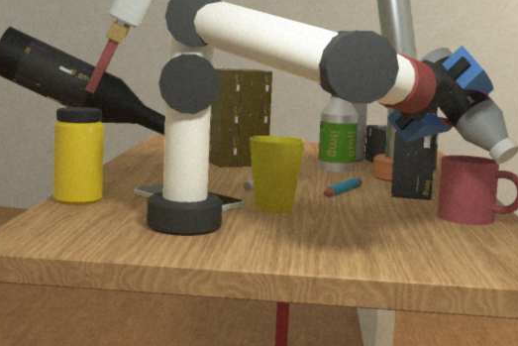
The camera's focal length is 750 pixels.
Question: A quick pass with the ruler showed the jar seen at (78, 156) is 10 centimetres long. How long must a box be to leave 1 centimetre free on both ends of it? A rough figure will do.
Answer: 12 centimetres

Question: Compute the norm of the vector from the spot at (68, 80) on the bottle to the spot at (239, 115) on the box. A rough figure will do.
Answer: 24 centimetres

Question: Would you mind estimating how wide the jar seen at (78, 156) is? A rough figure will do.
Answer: 5 centimetres

